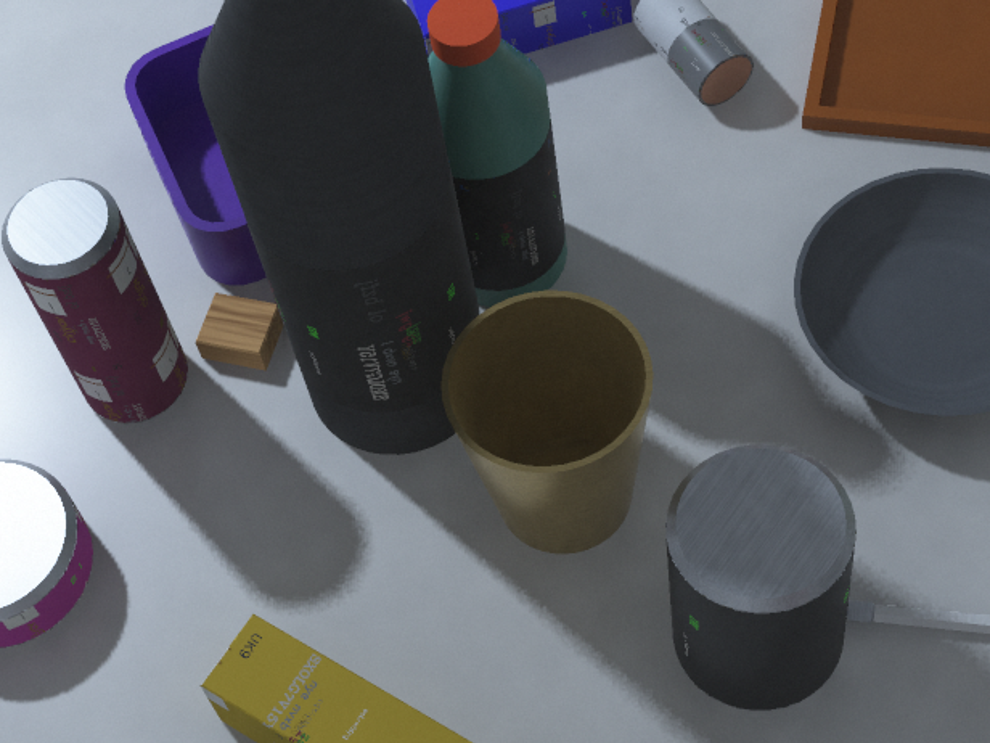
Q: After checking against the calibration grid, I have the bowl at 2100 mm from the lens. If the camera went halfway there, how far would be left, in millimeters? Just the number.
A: 1050
